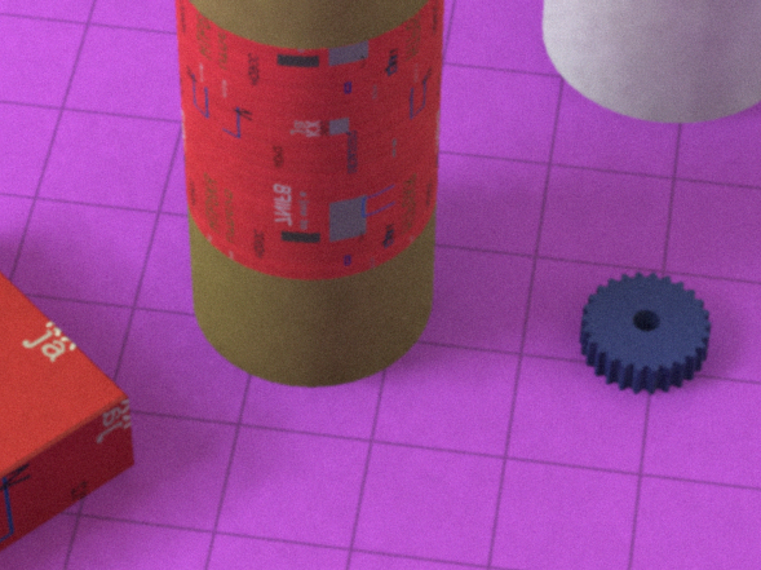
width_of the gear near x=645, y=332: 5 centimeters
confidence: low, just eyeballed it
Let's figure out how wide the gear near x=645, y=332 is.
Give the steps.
Distance ≈ 72.0 cm
Endpoints: (582, 324), (708, 342)
Size in pixels = √((708 - 582)² + (342 - 324)²) = 127 px
Focal length ≈ 2970 px
Actual size = distance · size in pixels / focal length = 72.0 · 127 / 2970 = 3.1 cm
